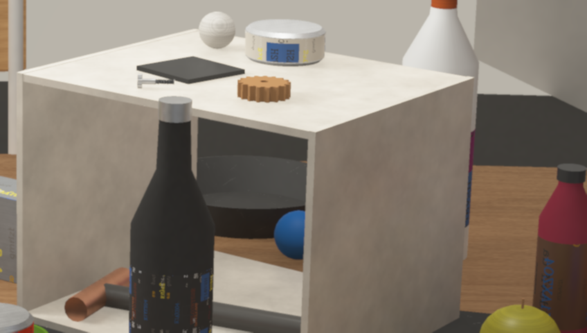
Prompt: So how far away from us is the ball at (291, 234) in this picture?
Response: 7.4 feet

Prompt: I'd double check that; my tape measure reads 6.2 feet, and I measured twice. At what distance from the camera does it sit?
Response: 6.2 feet

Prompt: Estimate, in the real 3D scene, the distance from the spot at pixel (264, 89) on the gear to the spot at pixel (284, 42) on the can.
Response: 0.4 feet

